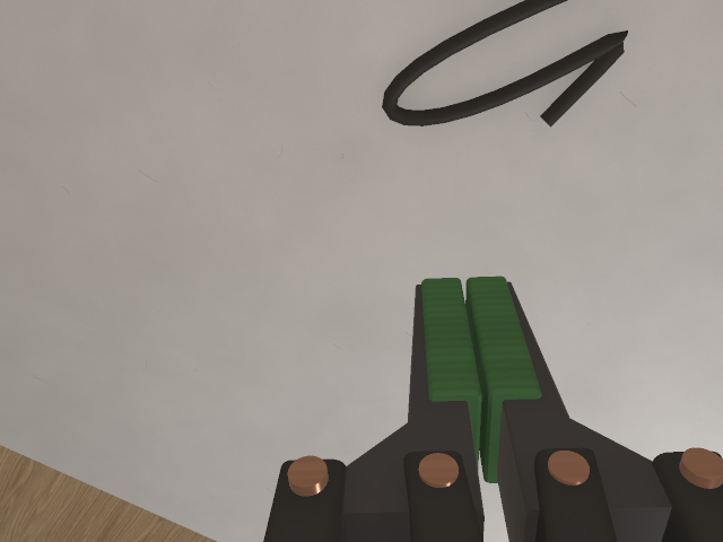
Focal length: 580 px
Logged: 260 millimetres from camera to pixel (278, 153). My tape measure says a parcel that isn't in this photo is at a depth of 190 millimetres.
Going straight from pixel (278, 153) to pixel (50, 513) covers 1636 millimetres.
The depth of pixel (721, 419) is 315 millimetres.
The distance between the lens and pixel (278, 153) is 260 millimetres.
